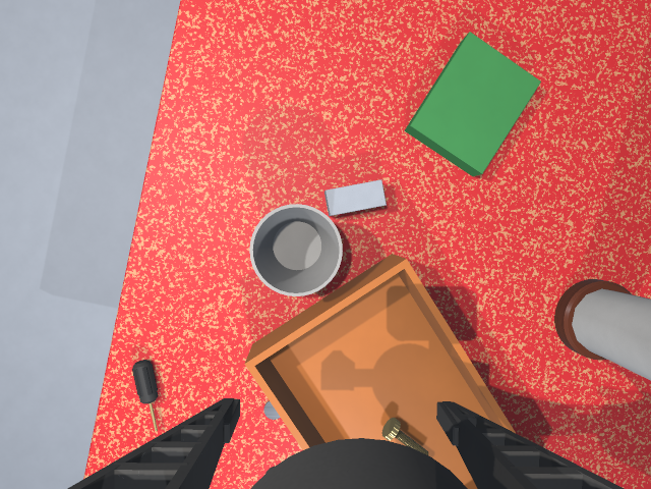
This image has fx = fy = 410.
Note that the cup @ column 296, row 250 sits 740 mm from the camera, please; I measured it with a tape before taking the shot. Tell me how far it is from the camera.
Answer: 740 mm
